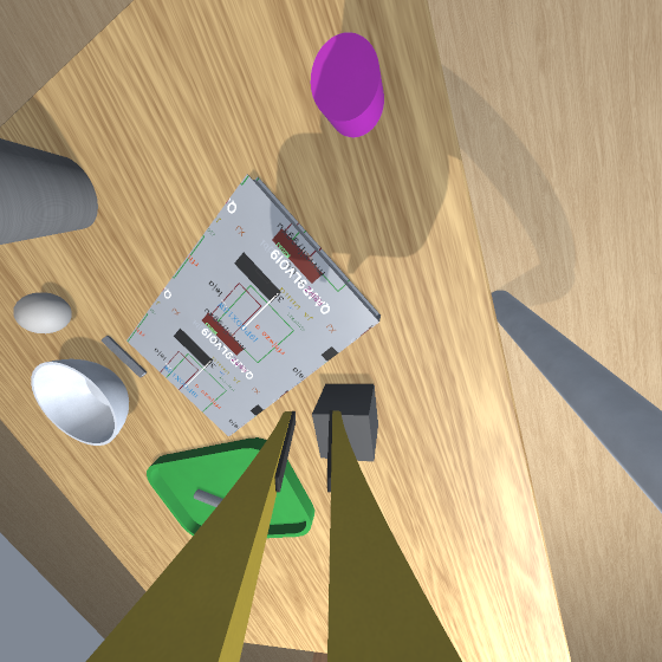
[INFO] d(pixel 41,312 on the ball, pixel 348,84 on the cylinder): 0.316 meters
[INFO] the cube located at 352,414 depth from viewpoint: 0.212 meters
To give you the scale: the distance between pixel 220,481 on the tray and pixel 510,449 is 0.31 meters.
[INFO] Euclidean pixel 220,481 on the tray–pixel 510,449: 0.31 meters
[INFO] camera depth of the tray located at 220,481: 0.343 meters
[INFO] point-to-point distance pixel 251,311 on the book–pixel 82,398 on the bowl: 0.26 meters
